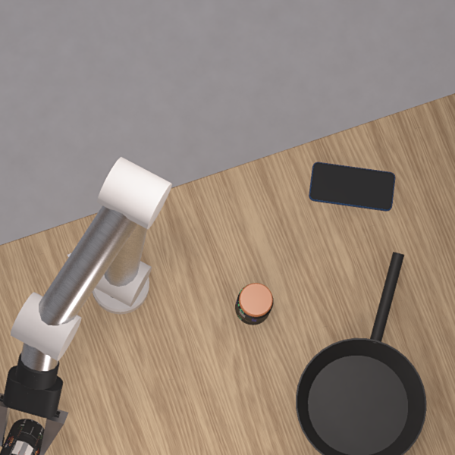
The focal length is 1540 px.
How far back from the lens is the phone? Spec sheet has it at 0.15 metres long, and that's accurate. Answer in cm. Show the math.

Real span ≈ 15.0 cm (from the question)
Opposite edges: (310, 180), (392, 192)
Span in the image = sqrt((392 - 310)^2 + (192 - 180)^2) = 83 px
Distance from the camera = focal length * real span / span in the image = 1540 * 15.0 / 83 = 278.3 cm
